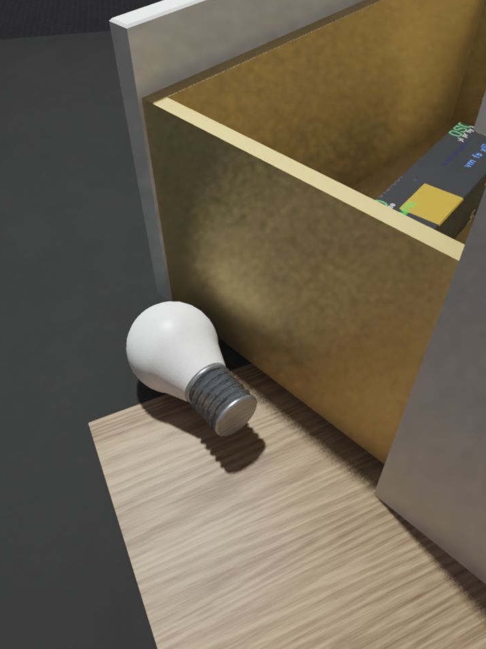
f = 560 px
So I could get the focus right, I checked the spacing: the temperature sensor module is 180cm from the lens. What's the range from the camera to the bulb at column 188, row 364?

26.9cm

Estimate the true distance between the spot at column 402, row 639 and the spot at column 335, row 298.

13.9cm

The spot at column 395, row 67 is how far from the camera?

37cm

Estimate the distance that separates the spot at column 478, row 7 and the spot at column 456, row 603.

40.1cm

